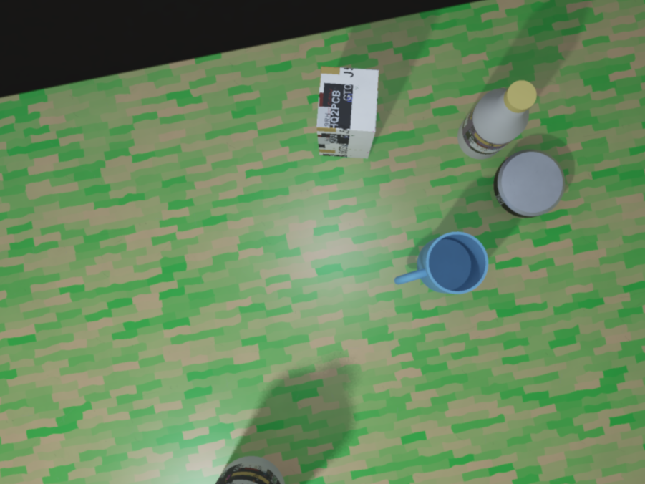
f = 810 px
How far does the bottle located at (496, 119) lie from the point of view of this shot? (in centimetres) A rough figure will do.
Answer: 88 cm
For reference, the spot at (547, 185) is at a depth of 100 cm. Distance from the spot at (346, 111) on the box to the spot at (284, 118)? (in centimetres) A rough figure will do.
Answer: 20 cm
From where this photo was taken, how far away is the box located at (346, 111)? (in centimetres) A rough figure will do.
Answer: 86 cm
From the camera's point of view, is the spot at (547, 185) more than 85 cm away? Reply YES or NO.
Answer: YES
